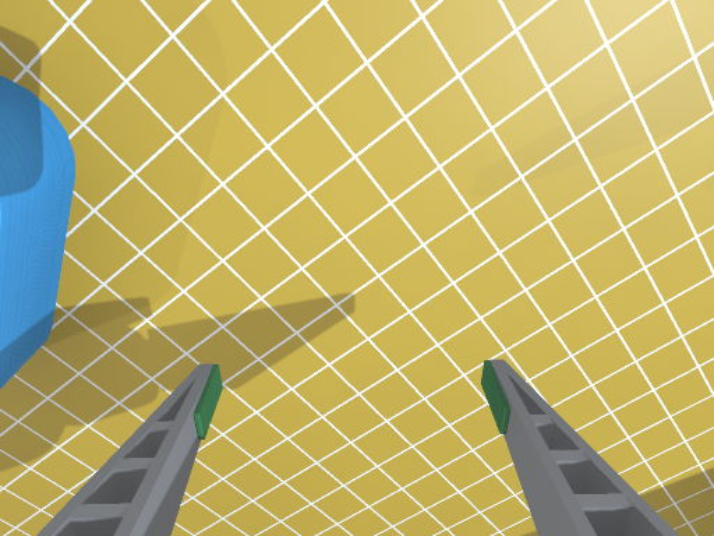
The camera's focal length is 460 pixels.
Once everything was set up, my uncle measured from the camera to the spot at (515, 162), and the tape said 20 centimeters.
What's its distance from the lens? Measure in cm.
20 centimeters
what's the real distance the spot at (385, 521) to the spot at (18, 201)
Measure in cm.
27.3 centimeters
